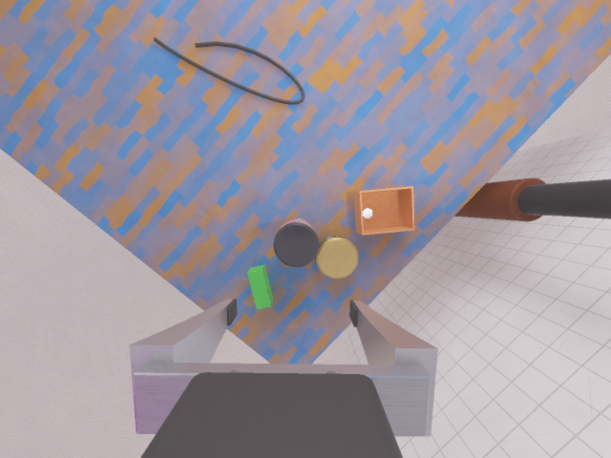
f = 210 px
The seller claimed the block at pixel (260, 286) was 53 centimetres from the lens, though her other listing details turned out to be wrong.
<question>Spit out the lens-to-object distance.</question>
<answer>42.6 centimetres</answer>
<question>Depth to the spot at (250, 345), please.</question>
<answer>47.8 centimetres</answer>
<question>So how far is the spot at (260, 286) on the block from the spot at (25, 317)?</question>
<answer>203.6 centimetres</answer>
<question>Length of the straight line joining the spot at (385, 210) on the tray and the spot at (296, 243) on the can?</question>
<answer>22 centimetres</answer>
